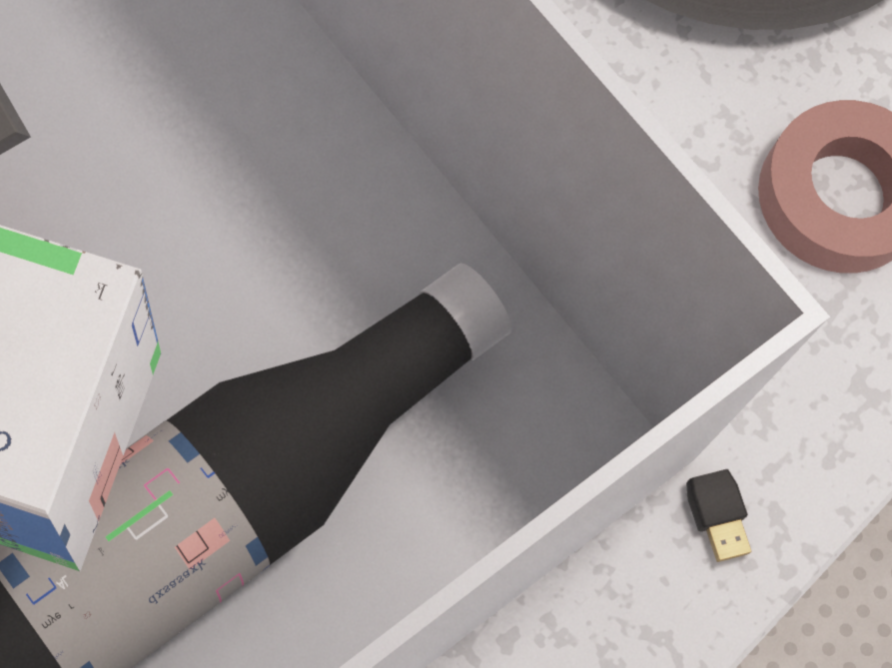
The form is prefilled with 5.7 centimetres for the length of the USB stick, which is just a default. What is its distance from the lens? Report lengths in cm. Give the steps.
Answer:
Actual size ≈ 3.0 cm
Opposite edges: (706, 473), (734, 558)
Size in the image = √((734 − 706)² + (558 − 473)²) = 89 px
Focal length ≈ 1960 px
Depth = focal length × actual size / size in the image = 1960 × 3.0 / 89 = 66.1 cm
